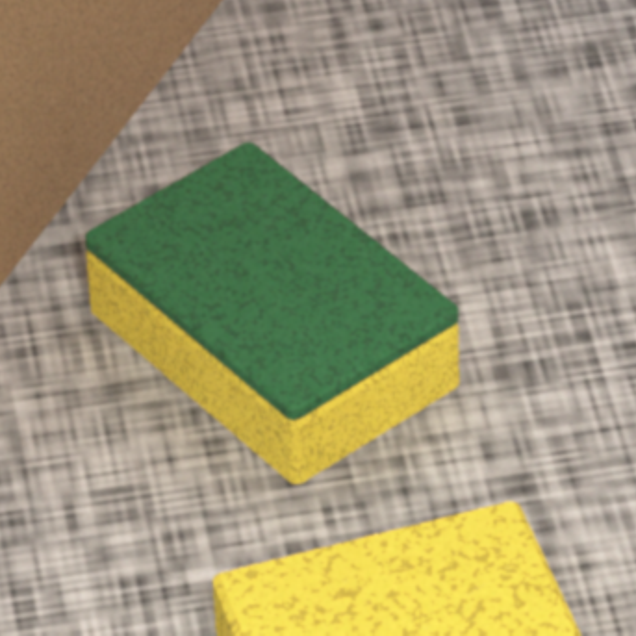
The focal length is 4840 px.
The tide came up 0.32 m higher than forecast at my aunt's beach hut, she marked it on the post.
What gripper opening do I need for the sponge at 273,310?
The width of the sponge at 273,310 is 0.07 m.
